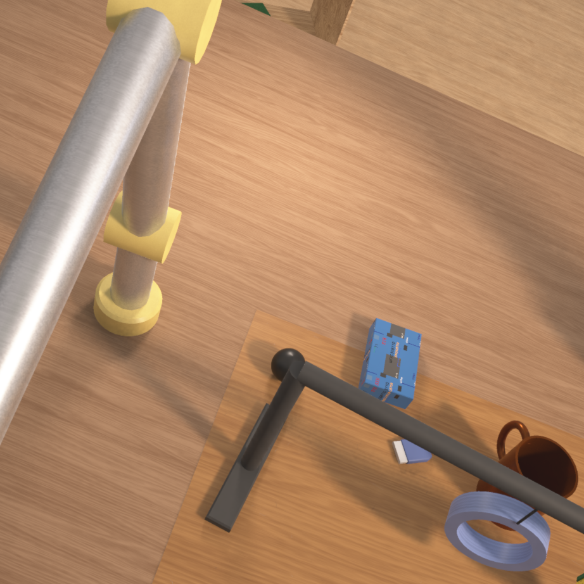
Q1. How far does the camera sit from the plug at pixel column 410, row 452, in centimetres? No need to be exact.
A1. 94 centimetres.

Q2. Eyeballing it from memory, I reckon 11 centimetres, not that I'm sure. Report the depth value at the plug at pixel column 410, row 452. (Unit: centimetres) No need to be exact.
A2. Looks like 94 centimetres.

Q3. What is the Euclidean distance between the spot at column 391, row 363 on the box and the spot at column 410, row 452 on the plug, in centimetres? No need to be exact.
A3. Looks like 12 centimetres.

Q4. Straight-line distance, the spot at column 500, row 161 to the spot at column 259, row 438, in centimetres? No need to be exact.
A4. Around 78 centimetres, point to point.

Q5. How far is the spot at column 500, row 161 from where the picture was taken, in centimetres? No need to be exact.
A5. I'd say 136 centimetres.

